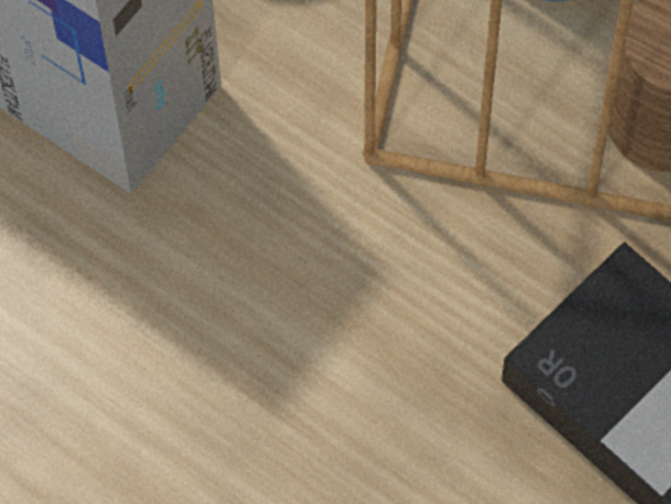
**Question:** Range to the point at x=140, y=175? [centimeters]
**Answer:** 107.4

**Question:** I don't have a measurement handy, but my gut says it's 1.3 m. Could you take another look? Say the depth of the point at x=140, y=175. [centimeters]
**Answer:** 107.4

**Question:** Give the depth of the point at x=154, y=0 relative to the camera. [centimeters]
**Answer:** 97.8

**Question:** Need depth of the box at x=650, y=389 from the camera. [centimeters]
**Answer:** 101.4

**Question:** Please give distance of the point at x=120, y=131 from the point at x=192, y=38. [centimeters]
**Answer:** 4.6

